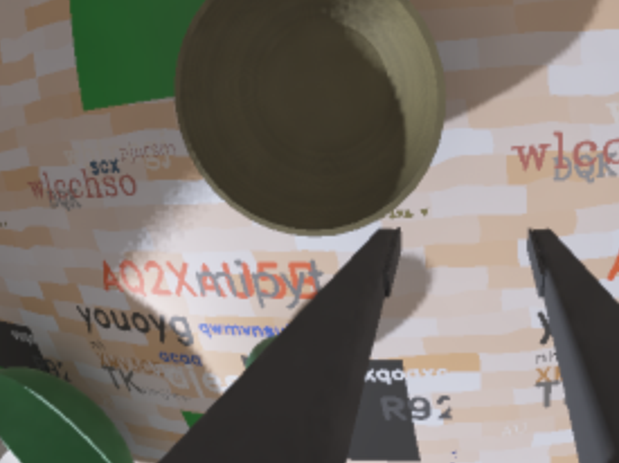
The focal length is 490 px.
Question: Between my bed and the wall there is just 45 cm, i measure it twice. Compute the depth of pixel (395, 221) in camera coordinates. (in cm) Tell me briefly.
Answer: It's 23.3 cm away.

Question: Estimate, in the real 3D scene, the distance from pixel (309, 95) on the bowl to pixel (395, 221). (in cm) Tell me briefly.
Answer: My estimate is 7.2 cm.

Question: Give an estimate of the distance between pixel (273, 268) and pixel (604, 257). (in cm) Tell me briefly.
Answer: 17 cm

